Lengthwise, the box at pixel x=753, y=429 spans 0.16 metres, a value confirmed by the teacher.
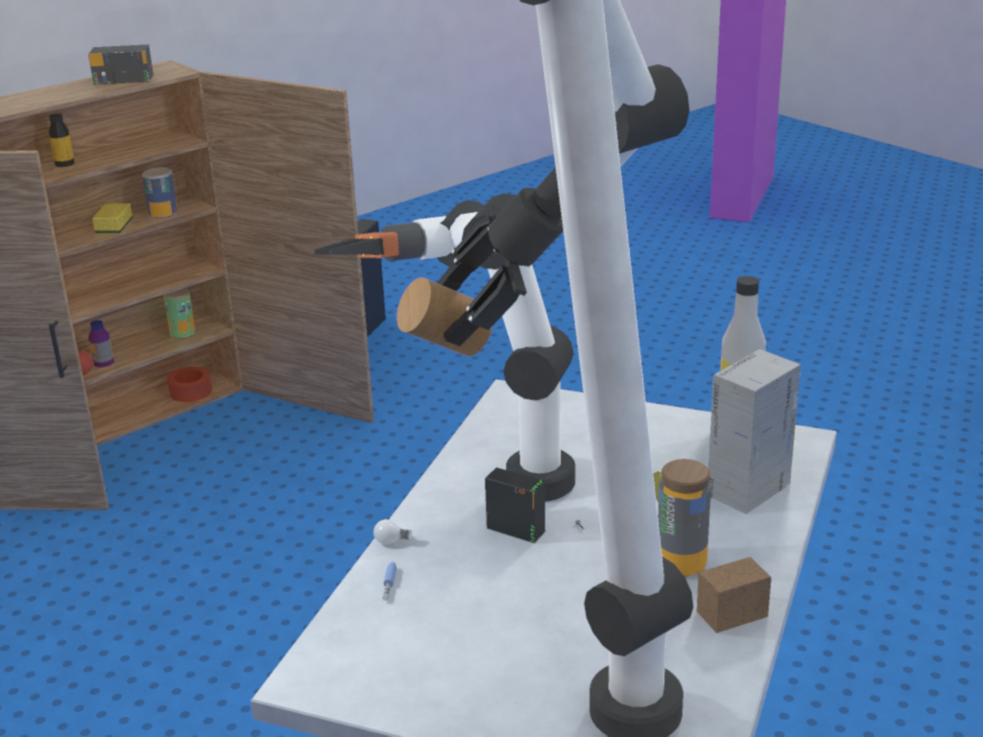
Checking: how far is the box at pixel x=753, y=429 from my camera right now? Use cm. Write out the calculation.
True span = 16.0 cm (your figure)
Opposite edges: (744, 512), (759, 349)
Span in the image = sqrt((759 - 744)^2 + (512 - 349)^2) = 164 px
Focal length ≈ 1330 px
Distance from the camera = focal length * true span / span in the image = 1330 * 16.0 / 164 = 129.8 cm
